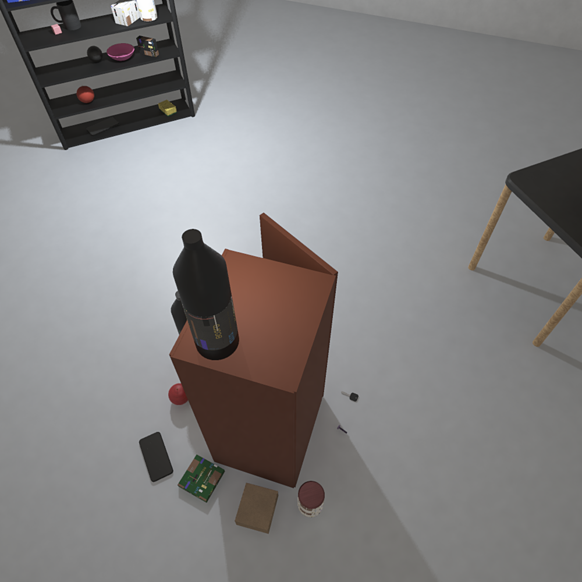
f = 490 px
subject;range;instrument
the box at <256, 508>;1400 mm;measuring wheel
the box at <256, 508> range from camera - 1400 mm
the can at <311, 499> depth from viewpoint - 1361 mm
